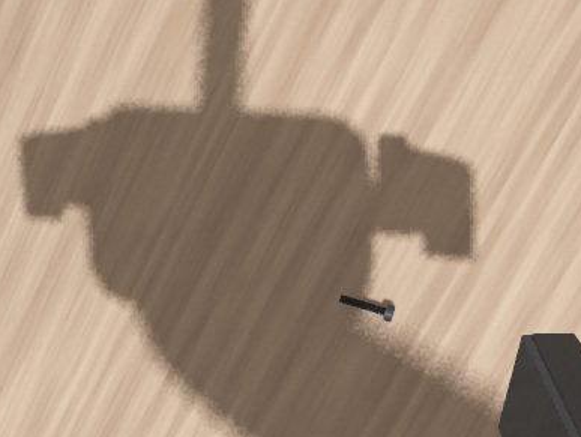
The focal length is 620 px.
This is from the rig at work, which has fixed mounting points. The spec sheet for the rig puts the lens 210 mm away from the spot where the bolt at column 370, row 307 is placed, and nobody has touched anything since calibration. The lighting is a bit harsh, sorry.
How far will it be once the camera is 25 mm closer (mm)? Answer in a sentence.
Going by the figure you gave, it's 185 mm.
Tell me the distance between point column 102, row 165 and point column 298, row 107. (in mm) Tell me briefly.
79 mm
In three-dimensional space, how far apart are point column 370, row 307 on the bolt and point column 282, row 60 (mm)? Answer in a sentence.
I get 92 mm.
